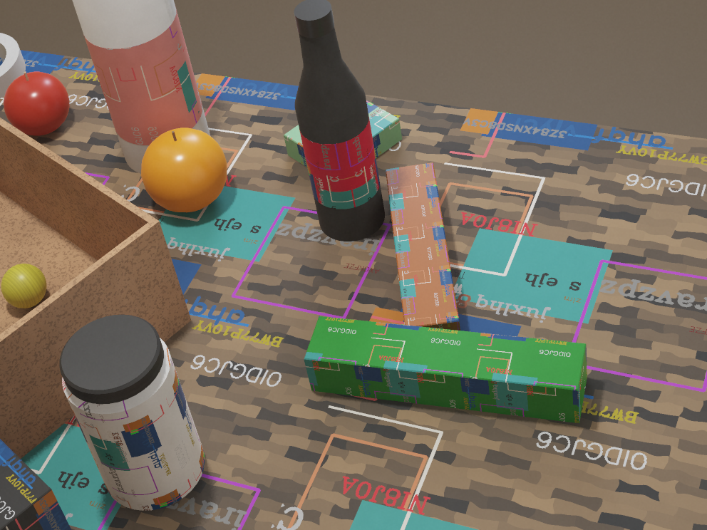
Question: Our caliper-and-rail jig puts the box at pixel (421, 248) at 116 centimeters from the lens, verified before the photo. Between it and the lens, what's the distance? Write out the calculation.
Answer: Distance ≈ 116.0 cm (given)
No estimate is needed, so the answer is 116.0 cm.
